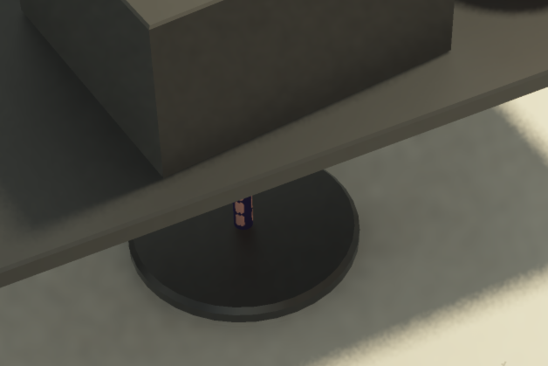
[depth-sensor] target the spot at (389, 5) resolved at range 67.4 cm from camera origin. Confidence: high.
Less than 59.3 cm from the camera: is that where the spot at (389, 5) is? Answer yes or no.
no
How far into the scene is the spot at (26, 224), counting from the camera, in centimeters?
64.3 cm
